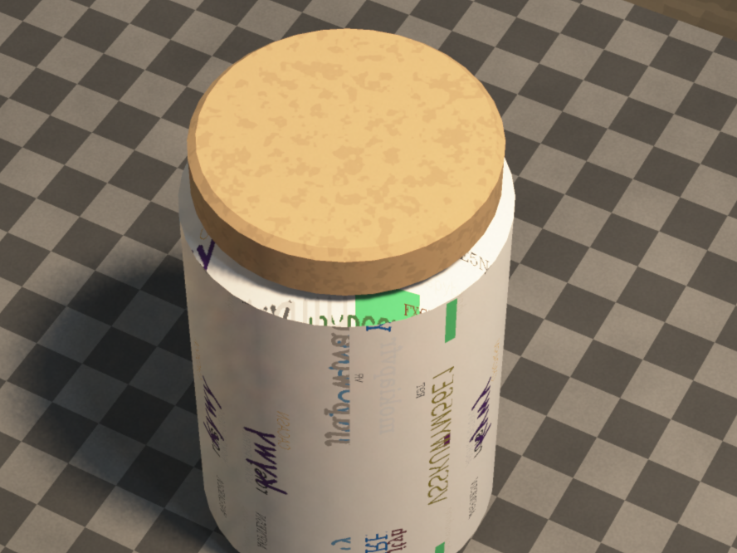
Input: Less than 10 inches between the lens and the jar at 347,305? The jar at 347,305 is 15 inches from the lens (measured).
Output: No.
